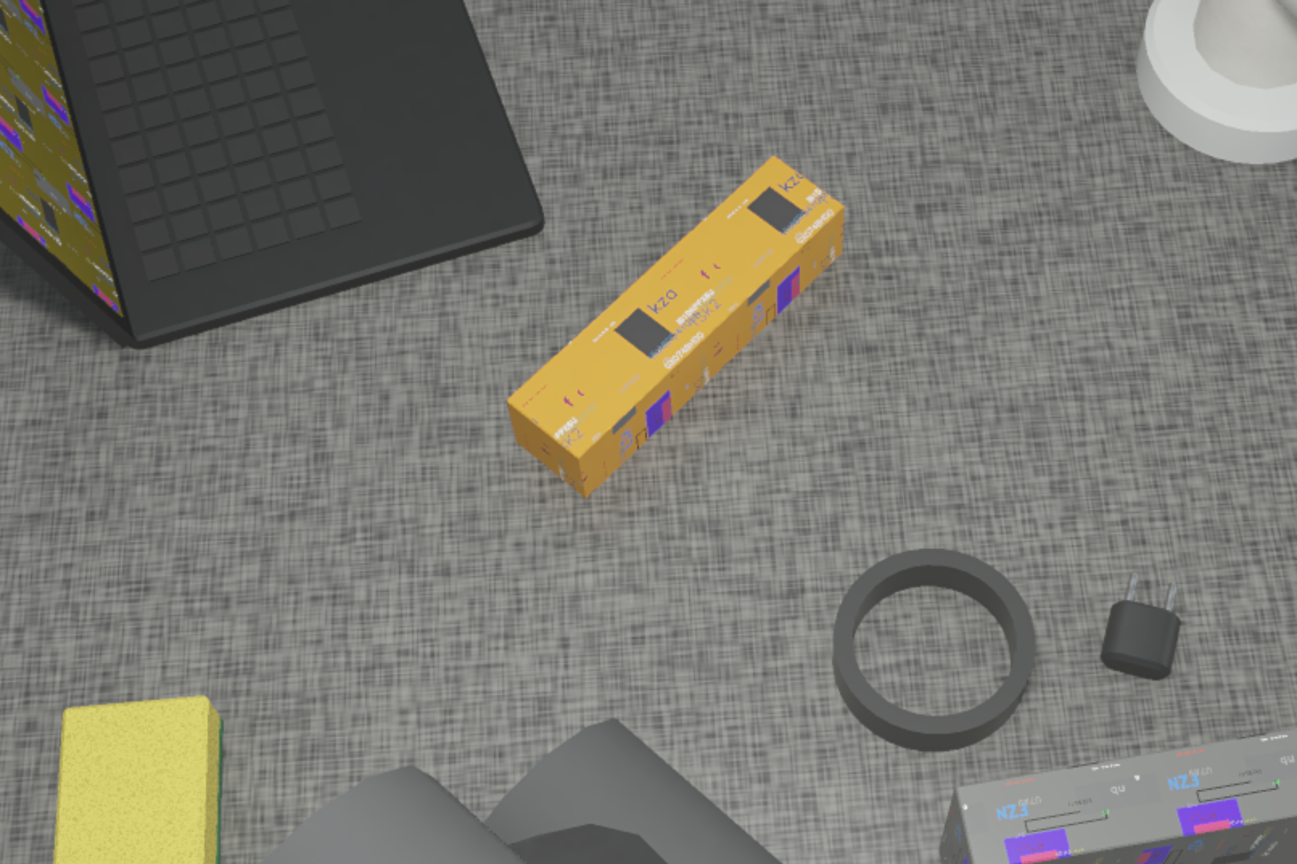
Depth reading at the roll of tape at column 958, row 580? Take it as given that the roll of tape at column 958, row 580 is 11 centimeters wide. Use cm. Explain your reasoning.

Actual size = 11.0 cm (given)
Endpoints: (834, 643), (1033, 656)
Apparent size = sqrt((1033 - 834)^2 + (656 - 643)^2) = 199 px
Focal length: about 1920 px
Depth = focal length * actual size / apparent size = 1920 * 11.0 / 199 = 106.1 cm
